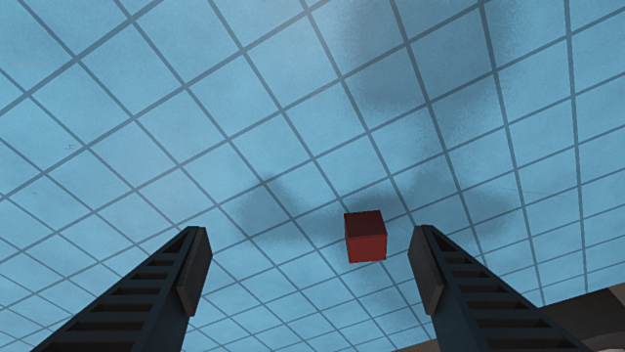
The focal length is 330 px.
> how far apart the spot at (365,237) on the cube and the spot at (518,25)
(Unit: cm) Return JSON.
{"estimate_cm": 12.2}
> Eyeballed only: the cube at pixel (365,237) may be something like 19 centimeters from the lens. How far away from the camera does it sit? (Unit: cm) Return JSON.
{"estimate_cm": 18.2}
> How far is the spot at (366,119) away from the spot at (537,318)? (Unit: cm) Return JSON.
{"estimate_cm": 10.8}
